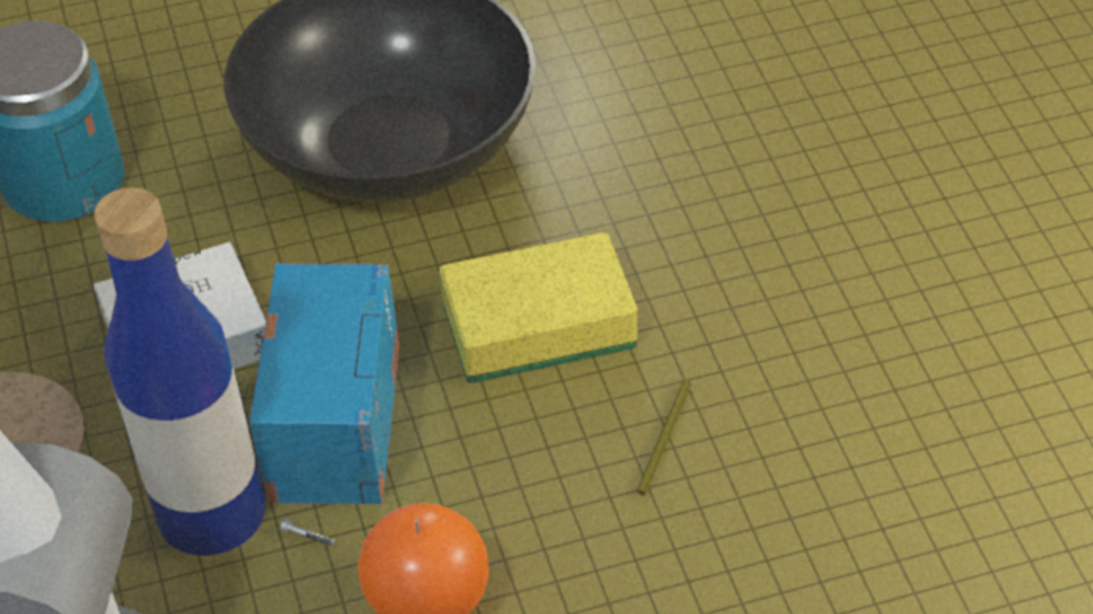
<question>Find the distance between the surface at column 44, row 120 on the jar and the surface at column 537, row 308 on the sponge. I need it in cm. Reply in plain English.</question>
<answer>About 31.2 cm apart.</answer>
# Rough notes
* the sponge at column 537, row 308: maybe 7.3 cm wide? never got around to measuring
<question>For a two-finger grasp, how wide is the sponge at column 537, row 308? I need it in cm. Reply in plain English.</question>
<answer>It's about 7.2 cm across.</answer>
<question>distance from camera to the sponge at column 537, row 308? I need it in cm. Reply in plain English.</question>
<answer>That's 116.4 cm.</answer>
